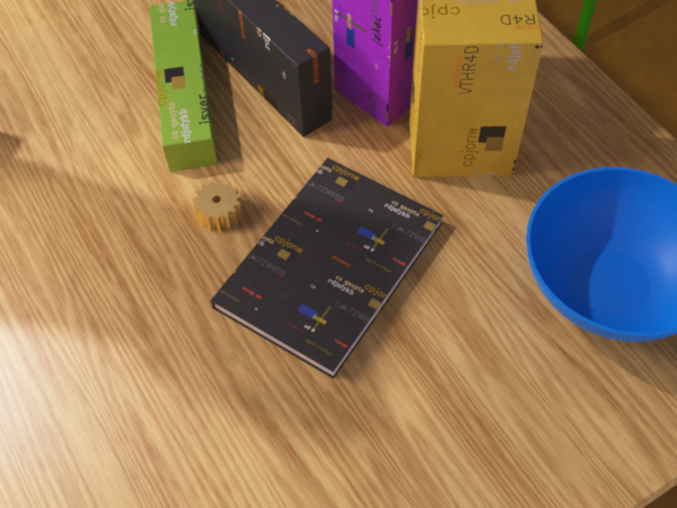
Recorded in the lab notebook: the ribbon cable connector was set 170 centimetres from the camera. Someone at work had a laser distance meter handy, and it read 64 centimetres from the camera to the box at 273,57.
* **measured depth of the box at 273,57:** 64 centimetres
